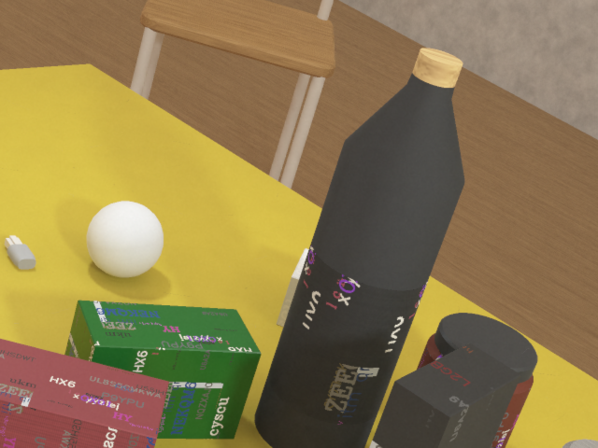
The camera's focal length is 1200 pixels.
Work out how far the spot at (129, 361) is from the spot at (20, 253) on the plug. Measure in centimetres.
About 24.4 centimetres.
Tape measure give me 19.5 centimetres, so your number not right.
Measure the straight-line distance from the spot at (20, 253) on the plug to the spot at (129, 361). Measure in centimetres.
19.5 centimetres.
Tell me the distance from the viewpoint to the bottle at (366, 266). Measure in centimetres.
About 65.5 centimetres.
